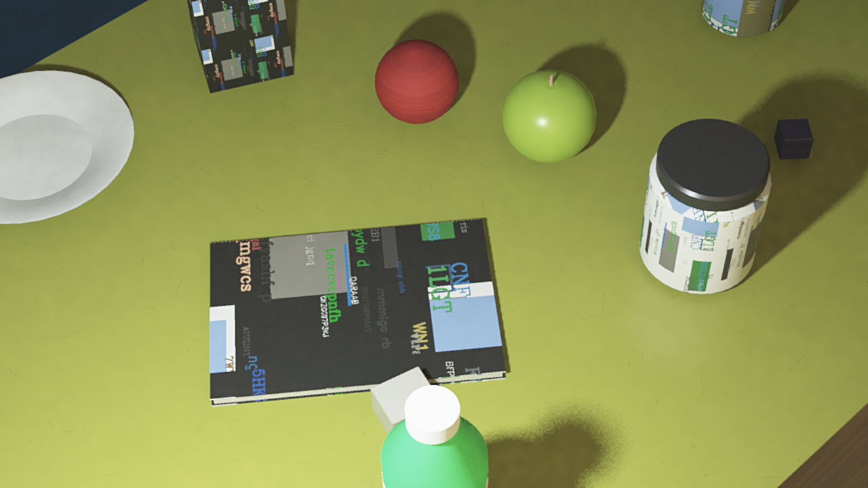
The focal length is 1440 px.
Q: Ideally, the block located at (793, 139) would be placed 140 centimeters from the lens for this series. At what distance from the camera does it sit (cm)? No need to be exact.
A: Depth: 111 centimeters.
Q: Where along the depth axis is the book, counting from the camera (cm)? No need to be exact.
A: Depth: 103 centimeters.
